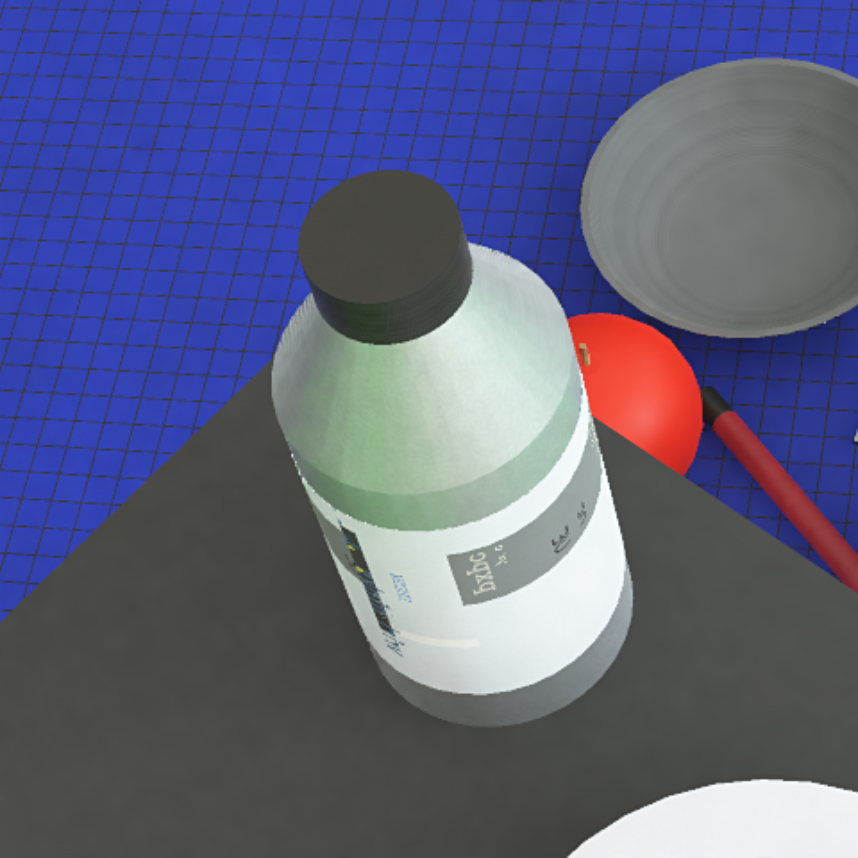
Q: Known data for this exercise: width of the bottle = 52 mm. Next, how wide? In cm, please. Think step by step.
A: Physical span: about 5.2 cm, as given
Answer: 5.2 cm
